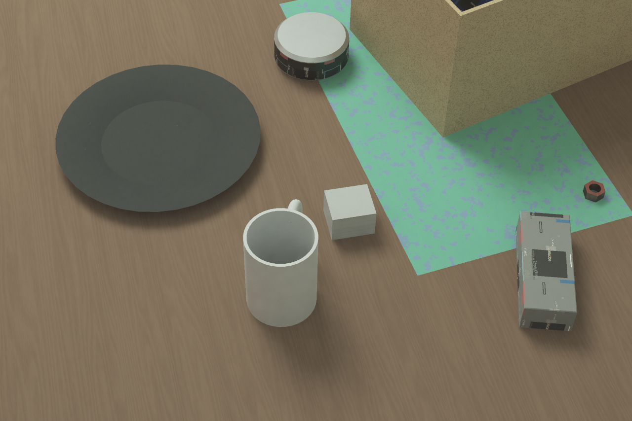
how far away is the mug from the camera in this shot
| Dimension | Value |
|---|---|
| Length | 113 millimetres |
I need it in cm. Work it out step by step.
Physical size ≈ 11.3 cm (your figure)
Edges: (280, 208), (280, 326)
Size in the image = 326 - 208 = 118 px
Focal length ≈ 1140 px
Distance = focal length · physical size / size in the image = 1140 · 11.3 / 118 = 109.2 cm
